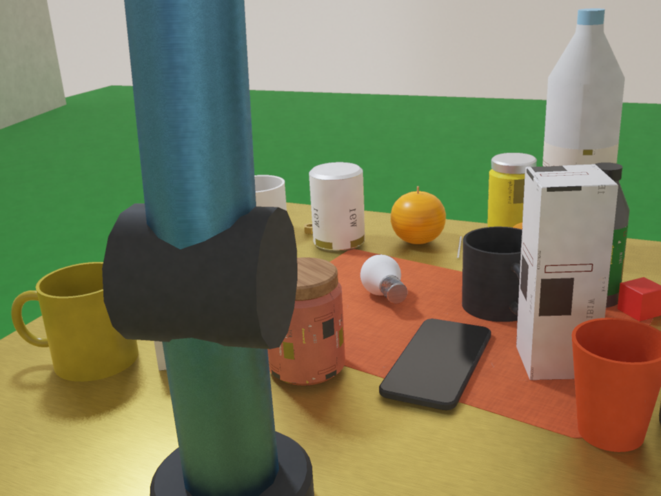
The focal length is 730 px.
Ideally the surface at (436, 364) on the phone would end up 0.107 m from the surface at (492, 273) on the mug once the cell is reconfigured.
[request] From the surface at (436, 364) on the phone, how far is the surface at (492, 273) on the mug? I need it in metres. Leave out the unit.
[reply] 0.133
